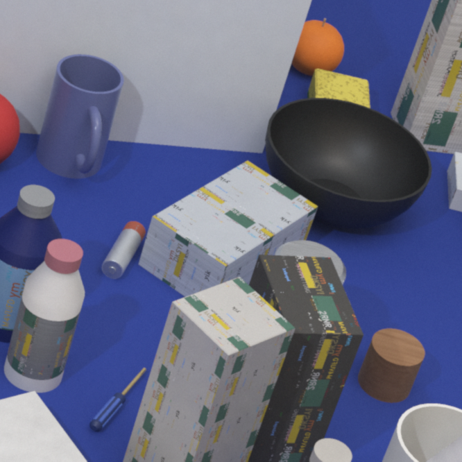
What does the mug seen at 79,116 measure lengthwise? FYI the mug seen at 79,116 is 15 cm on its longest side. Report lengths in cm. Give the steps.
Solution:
Actual size ~ 15.0 cm (your figure)
Answer: 15.0 cm
